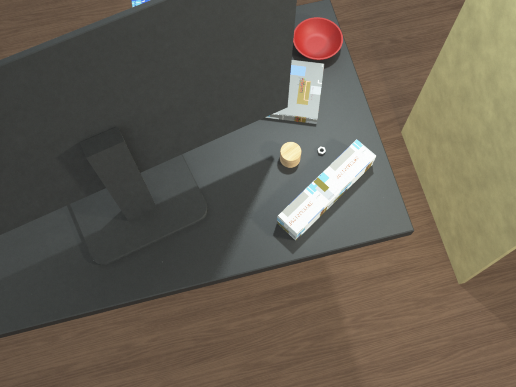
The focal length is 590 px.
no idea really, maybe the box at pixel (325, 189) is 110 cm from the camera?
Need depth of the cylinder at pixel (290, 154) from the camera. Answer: 106.5 cm
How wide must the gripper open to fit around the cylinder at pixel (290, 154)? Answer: 3.6 cm
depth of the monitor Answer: 78 cm
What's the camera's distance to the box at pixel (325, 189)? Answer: 103 cm
